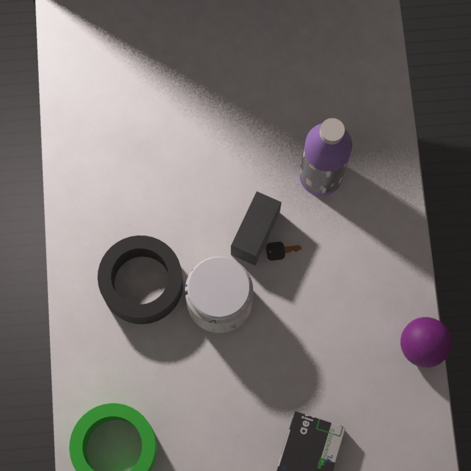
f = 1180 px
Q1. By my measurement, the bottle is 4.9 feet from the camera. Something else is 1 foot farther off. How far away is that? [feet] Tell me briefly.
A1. Going by the figure you gave, it's 5.9 feet.

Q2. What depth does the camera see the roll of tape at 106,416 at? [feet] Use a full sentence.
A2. Seen from the camera, the roll of tape at 106,416 lies at a depth of 4.9 feet.

